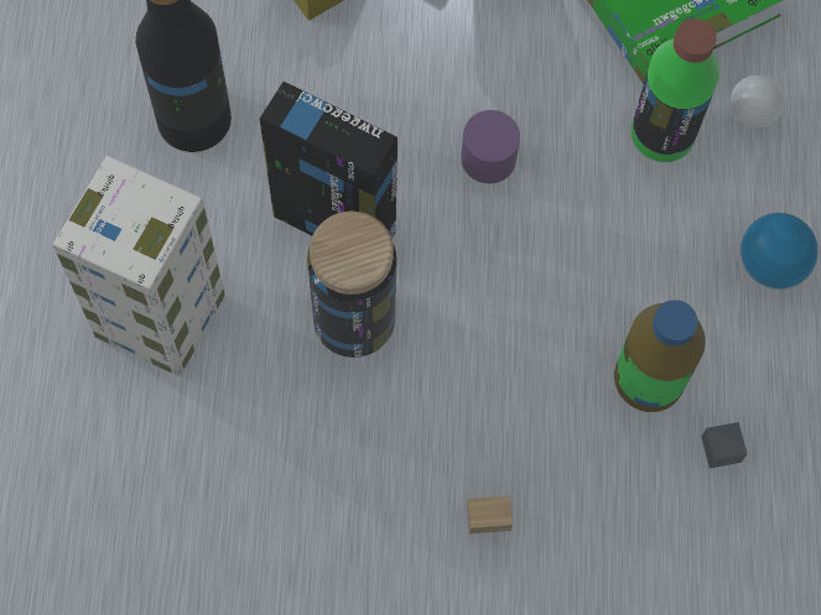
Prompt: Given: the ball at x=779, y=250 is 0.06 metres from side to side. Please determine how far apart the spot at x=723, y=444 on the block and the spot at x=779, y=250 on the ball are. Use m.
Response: 0.16

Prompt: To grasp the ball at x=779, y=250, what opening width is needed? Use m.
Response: 0.06

